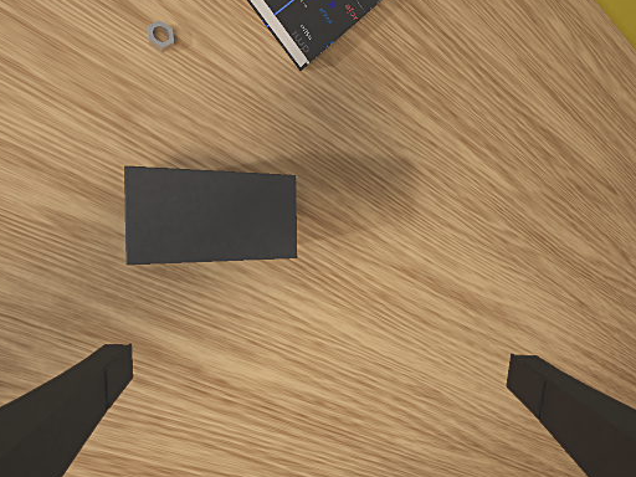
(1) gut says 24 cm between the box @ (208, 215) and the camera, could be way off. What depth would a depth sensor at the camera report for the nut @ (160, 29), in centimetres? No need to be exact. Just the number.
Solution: 27
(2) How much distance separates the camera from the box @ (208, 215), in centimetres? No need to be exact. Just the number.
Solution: 21
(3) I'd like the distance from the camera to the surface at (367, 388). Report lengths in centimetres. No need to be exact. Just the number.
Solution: 35
